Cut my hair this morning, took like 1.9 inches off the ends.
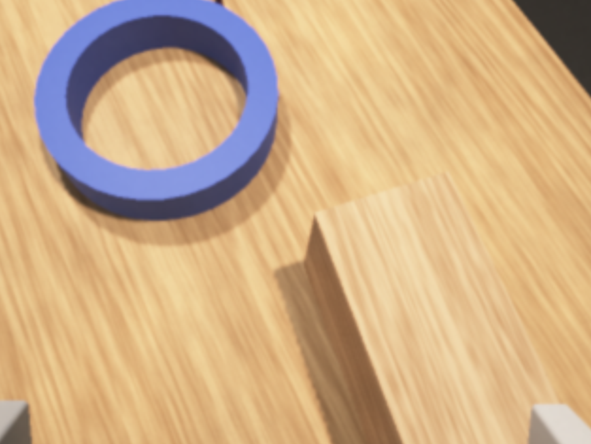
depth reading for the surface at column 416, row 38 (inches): 11.4
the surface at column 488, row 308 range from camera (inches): 7.2
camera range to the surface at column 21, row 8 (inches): 11.3
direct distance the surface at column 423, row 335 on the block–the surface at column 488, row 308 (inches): 0.9
